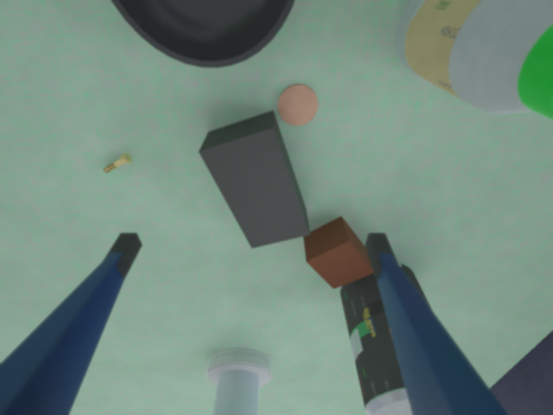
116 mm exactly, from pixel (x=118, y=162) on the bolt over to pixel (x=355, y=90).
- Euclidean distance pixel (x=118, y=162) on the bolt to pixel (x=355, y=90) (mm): 116
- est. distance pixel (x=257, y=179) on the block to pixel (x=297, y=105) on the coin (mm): 37
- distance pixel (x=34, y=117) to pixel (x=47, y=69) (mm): 25
